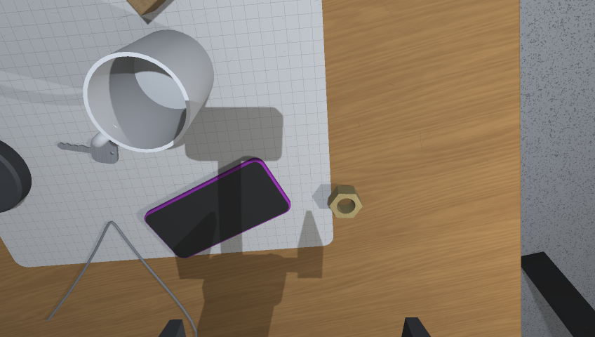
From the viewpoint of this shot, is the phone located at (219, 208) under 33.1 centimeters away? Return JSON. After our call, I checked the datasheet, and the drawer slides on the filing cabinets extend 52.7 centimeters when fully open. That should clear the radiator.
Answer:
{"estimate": false}
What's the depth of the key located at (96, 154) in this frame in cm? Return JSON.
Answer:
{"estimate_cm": 39.8}
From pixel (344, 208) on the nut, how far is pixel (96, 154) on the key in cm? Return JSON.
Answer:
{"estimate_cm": 27.6}
